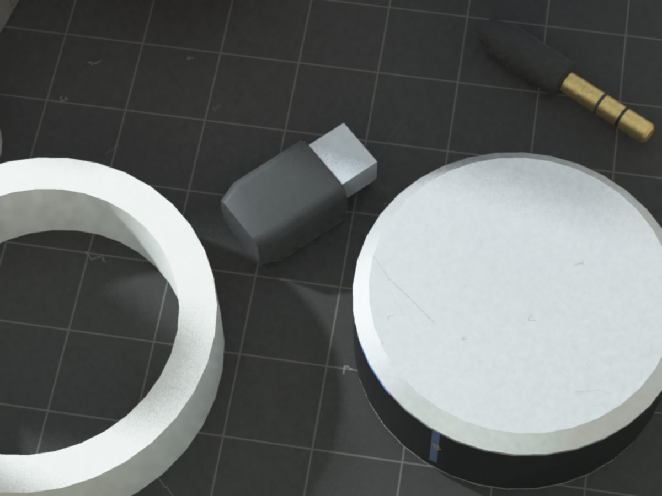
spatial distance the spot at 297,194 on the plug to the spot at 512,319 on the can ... 7.4cm
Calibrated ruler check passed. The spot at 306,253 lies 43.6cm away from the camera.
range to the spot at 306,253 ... 43.6cm
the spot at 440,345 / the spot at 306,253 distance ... 6.6cm
